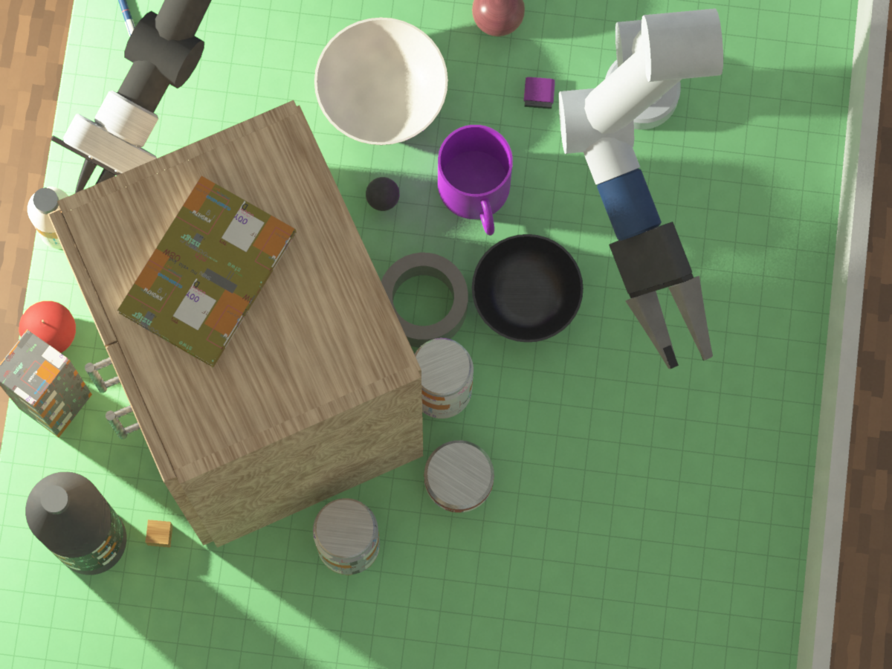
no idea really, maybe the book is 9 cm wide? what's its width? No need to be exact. Approx. 12 cm
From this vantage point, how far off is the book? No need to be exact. Approx. 272 cm
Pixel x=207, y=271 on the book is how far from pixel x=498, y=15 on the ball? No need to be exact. Approx. 69 cm
